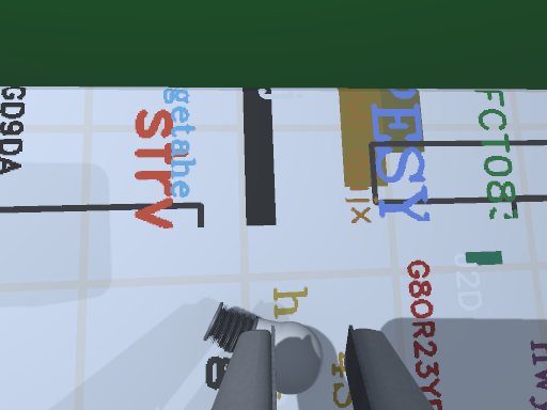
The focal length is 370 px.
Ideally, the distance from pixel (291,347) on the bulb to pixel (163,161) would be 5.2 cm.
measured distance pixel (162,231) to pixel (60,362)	4.8 cm
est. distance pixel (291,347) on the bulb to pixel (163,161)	7 cm
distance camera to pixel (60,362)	11 cm
